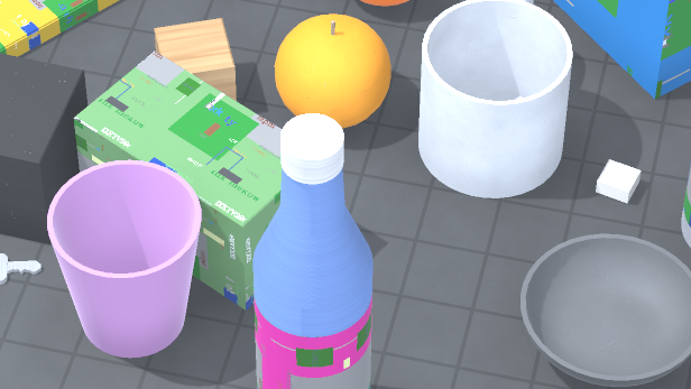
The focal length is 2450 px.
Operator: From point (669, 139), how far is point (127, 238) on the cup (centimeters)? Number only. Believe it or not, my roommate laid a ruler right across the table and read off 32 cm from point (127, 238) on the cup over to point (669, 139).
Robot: 32
